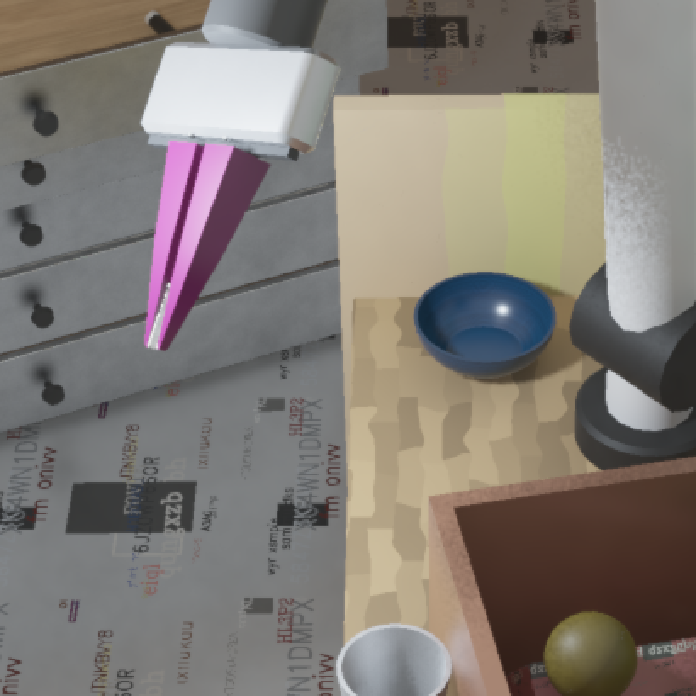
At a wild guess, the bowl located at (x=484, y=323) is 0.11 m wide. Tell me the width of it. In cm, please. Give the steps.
Depth ~ 191.1 cm
Endpoints: (415, 325), (554, 325)
Size in the image = 554 - 415 = 139 px
Focal length ~ 2440 px
Actual size = depth * size in the image / focal length = 191.1 * 139 / 2440 = 10.9 cm
